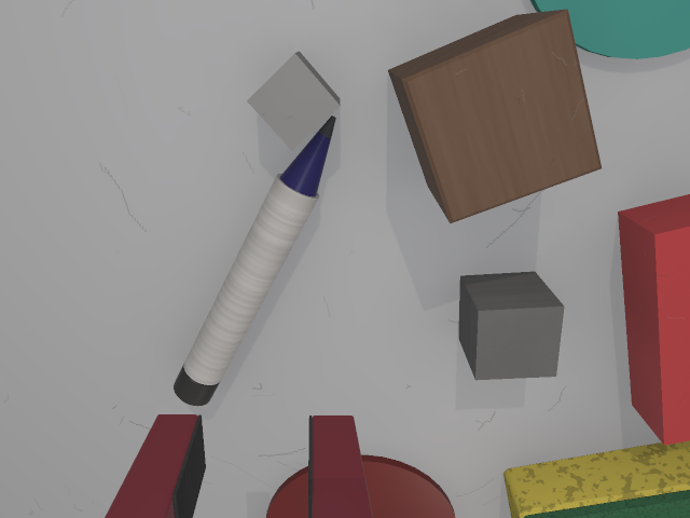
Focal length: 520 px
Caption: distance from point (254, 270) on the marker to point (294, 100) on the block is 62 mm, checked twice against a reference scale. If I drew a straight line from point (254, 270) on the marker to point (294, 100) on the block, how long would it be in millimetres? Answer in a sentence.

It comes to 62 mm.

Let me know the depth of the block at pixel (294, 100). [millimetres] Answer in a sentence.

The depth is 163 mm.

